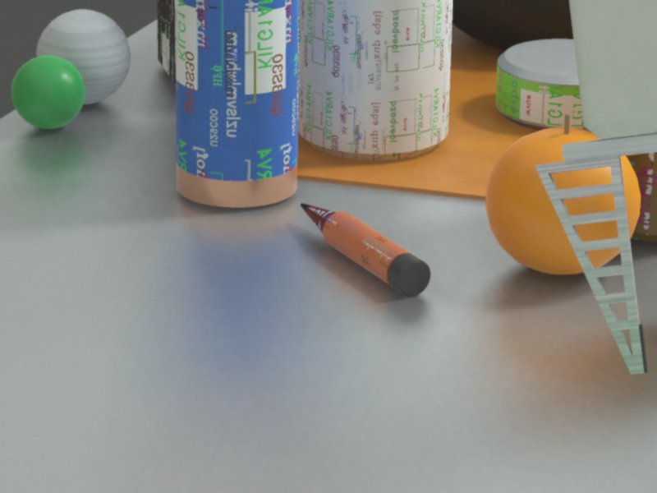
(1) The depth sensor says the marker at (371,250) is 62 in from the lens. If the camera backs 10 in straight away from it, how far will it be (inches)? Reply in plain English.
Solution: That would be 72 in.
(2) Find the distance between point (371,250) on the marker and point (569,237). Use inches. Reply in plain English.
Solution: 17.9 in
